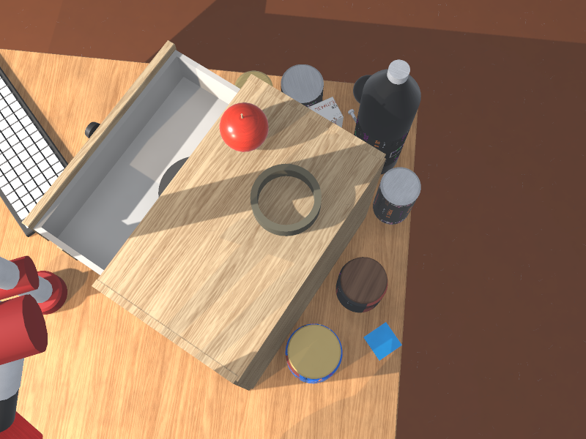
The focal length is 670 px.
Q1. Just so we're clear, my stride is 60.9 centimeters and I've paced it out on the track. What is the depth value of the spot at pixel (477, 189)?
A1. 214.2 centimeters

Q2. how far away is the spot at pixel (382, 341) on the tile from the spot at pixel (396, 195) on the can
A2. 25.1 centimeters

